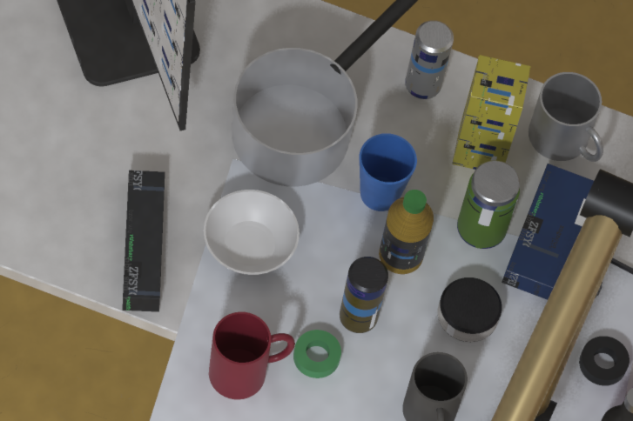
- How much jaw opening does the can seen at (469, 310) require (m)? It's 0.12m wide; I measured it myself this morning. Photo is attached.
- 0.12m
